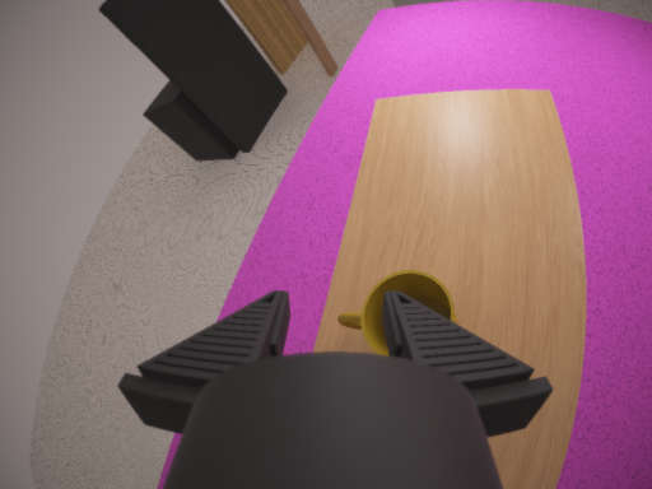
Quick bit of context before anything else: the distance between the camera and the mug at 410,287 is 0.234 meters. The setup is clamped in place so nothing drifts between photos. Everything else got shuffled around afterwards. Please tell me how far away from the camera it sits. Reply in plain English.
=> It's 0.234 meters, as stated.
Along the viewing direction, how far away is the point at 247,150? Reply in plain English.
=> That's 1.674 meters.
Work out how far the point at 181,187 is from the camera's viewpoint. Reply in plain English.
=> It's 1.918 meters away.
